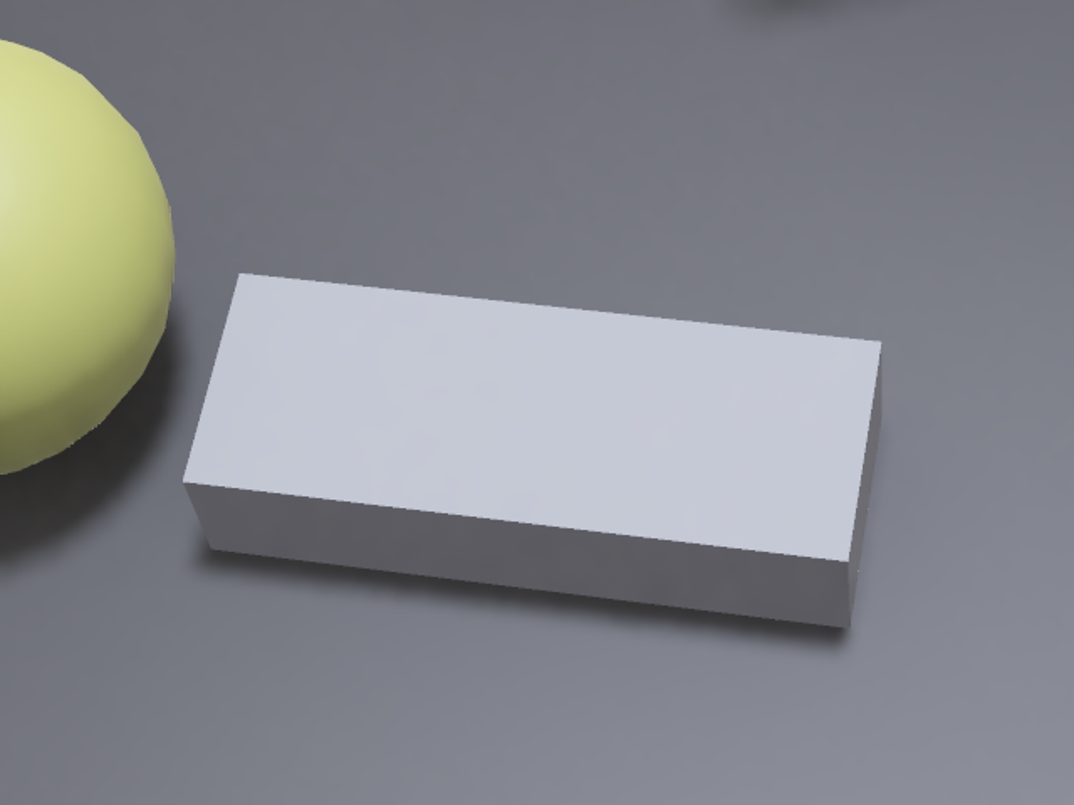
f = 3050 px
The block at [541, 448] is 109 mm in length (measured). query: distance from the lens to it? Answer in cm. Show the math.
Actual size: about 10.9 cm (given)
Edges: (204, 403), (869, 485)
Size in pixels = sqrt((869 - 204)^2 + (485 - 403)^2) = 670 px
Distance from the camera = focal length * actual size / size in pixels = 3050 * 10.9 / 670 = 49.6 cm
